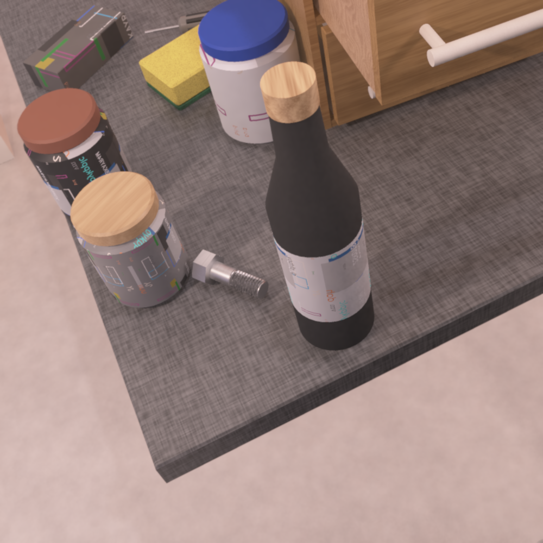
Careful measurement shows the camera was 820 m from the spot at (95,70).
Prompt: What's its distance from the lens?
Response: 820 m can't be right. It looks like about 820 mm.

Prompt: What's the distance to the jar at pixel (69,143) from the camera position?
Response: about 579 mm

